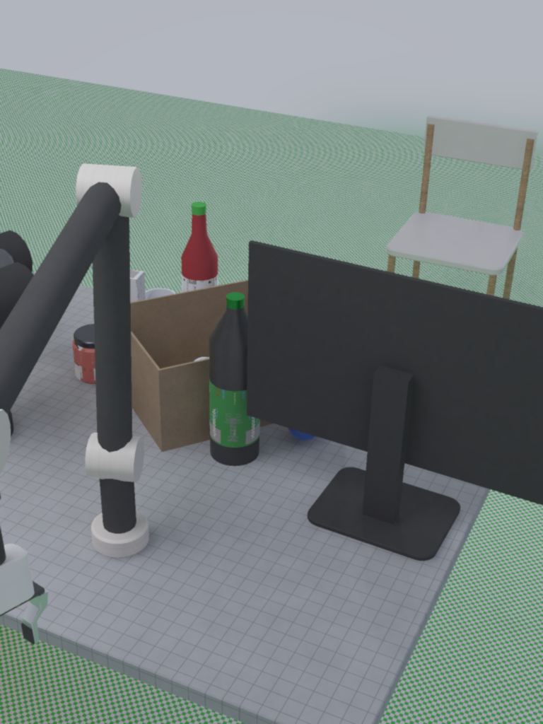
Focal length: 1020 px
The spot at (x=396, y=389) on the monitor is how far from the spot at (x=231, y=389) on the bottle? 0.314m
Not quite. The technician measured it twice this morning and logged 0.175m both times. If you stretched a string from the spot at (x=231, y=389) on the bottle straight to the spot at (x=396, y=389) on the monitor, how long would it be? 0.175m
